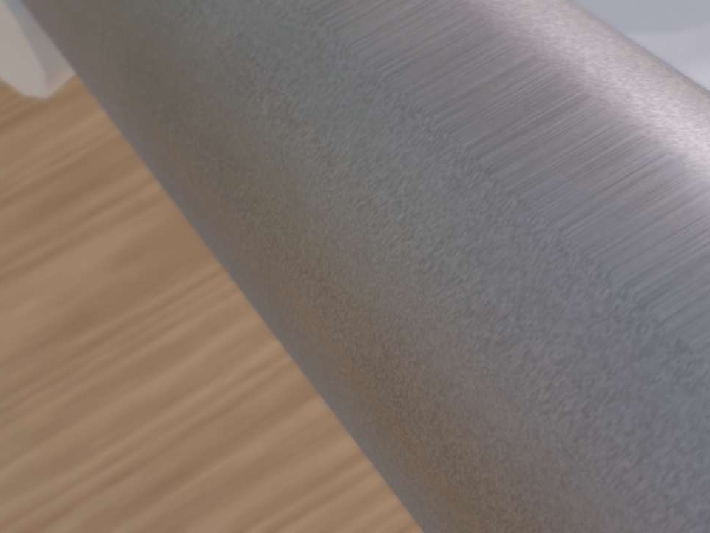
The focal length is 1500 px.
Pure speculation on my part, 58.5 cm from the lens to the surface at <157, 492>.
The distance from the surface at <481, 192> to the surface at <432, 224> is 0.7 cm.
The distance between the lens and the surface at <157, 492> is 48.2 cm.
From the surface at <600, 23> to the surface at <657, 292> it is 7 cm.
